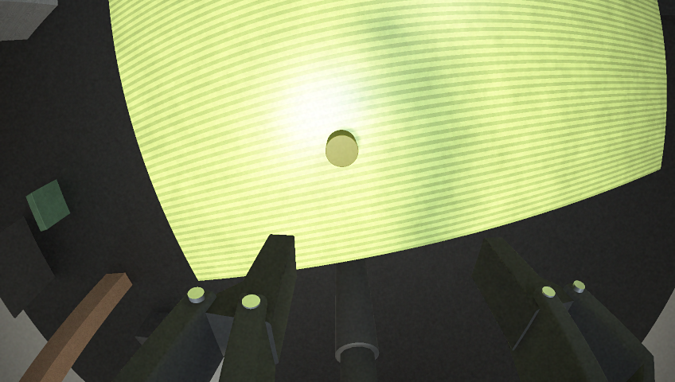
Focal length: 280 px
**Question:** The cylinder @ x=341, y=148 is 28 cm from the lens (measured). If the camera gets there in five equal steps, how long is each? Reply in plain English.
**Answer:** It works out to 5.6 cm.

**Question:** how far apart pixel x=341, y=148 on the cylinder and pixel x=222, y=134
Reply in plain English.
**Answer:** Straight-line distance, pixel x=341, y=148 on the cylinder to pixel x=222, y=134: 14.6 cm.

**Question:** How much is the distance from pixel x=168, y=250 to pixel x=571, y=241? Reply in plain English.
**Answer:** A string stretched from pixel x=168, y=250 to pixel x=571, y=241 would measure 191.4 cm.

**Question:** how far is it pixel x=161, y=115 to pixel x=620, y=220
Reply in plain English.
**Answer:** A string stretched from pixel x=161, y=115 to pixel x=620, y=220 would measure 200.5 cm.

